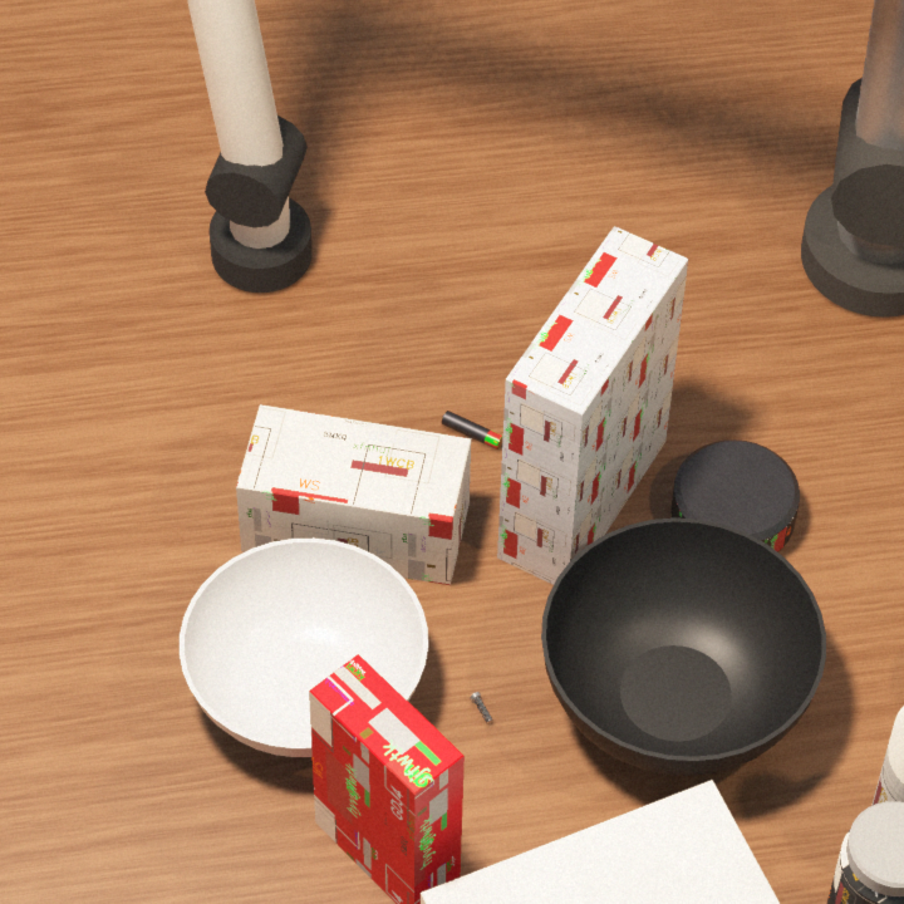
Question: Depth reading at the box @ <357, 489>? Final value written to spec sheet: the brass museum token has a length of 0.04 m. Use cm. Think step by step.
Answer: Actual span ~ 14.8 cm
Edge pixels: (240, 476), (466, 513)
Span in the image = sqrt((466 - 240)**2 + (513 - 476)**2) = 229 px
Focal length ~ 2870 px
Distance = focal length * actual span / span in the image = 2870 * 14.8 / 229 = 185.5 cm
